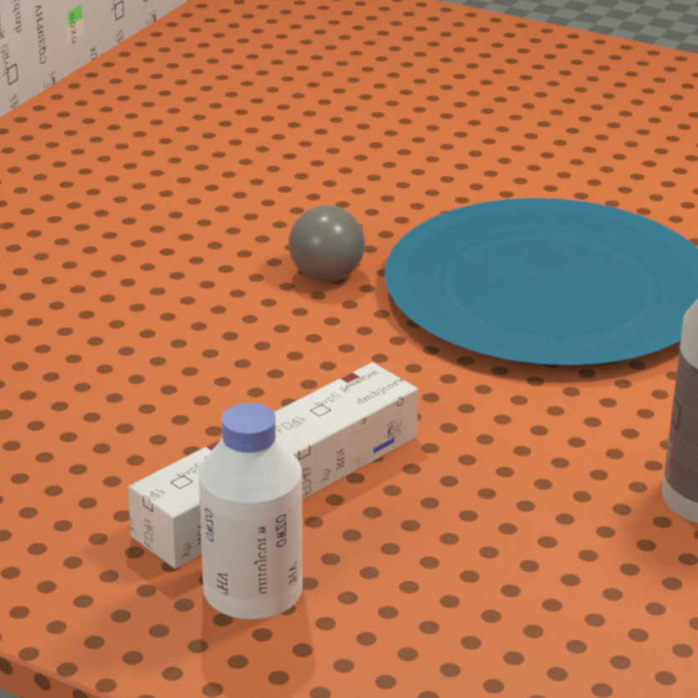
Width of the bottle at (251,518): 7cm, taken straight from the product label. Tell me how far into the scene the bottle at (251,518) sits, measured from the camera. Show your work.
Real size ≈ 7.0 cm, as given
Endpoints: (199, 511), (301, 511)
Apparent size = 301 - 199 = 102 px
Focal length ≈ 1910 px
Distance from the camera = focal length · real size / apparent size = 1910 · 7.0 / 102 = 131.1 cm
